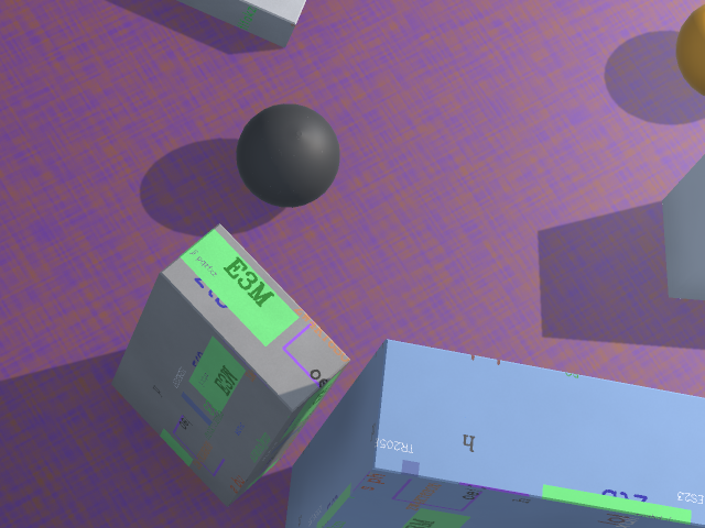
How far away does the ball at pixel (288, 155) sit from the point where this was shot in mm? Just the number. 1194
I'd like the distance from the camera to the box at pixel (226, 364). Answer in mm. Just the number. 1046
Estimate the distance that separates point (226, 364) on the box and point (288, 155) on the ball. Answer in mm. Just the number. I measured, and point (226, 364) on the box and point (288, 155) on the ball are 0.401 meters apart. 401
